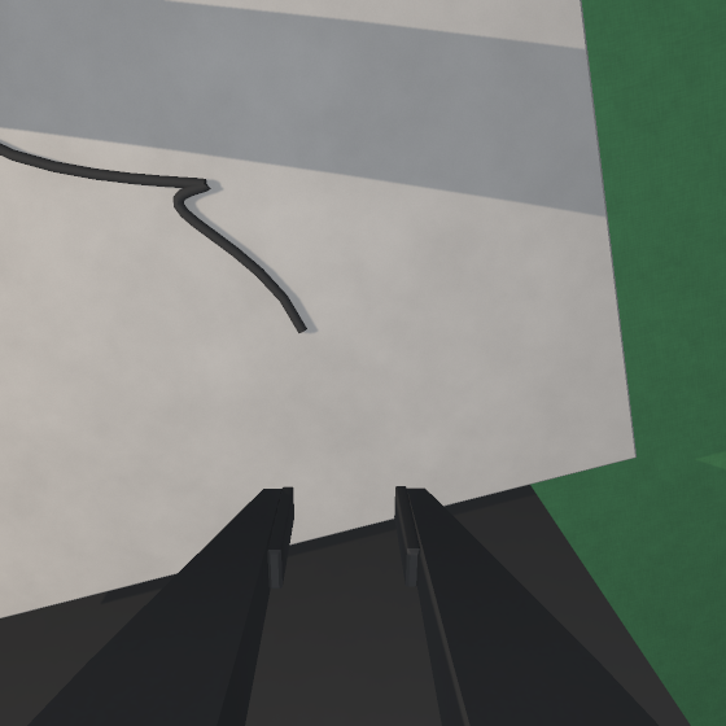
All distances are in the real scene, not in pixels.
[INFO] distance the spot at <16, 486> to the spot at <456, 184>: 37 cm
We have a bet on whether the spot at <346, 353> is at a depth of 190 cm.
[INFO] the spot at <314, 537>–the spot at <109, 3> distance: 36 cm
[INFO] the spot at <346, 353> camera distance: 34 cm
